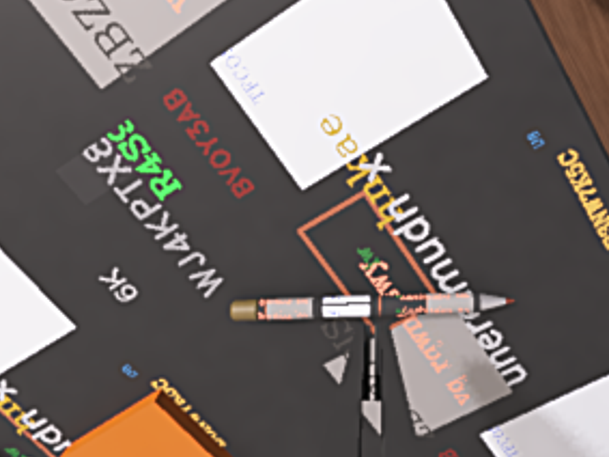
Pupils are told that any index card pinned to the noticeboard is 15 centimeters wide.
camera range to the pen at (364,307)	20 centimeters
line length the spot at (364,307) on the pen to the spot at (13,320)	15 centimeters
